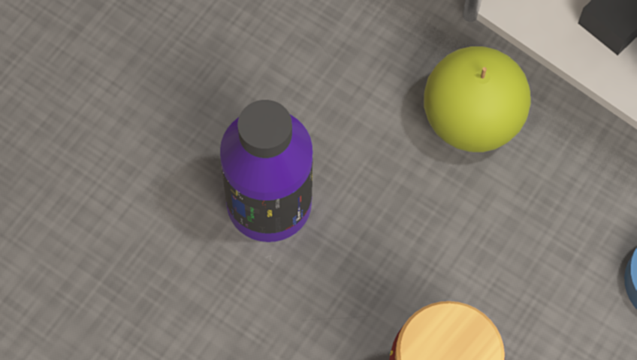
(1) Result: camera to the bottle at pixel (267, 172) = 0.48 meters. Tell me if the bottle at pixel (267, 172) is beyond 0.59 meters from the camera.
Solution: no
